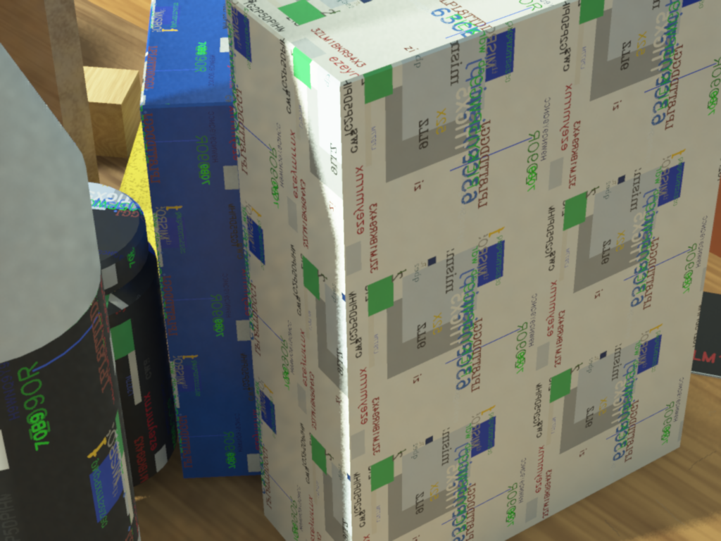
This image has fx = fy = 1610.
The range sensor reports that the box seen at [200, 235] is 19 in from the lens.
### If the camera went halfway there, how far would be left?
9.5 in

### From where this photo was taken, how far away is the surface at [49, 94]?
23.9 in

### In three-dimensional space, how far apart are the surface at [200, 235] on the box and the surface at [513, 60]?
4.8 in

